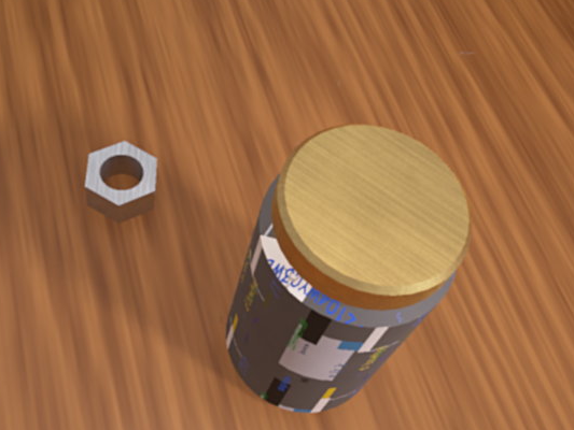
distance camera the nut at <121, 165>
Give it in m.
0.345 m
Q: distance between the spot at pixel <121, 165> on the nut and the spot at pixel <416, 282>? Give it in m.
0.186 m
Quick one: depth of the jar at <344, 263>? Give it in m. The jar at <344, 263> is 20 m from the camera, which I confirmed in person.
About 0.208 m, going by the photo. Is 20 m a typo?
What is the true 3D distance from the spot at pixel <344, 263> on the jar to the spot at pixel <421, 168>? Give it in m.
0.047 m
